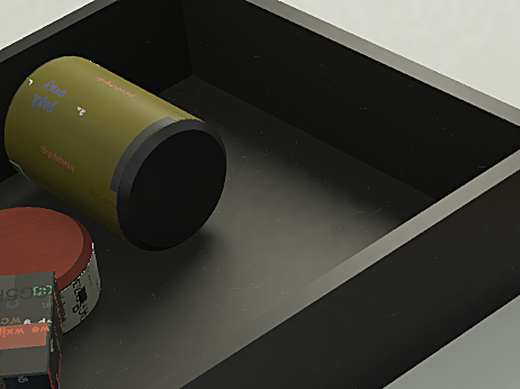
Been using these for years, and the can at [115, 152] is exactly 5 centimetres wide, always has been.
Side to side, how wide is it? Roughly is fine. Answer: 5 centimetres.
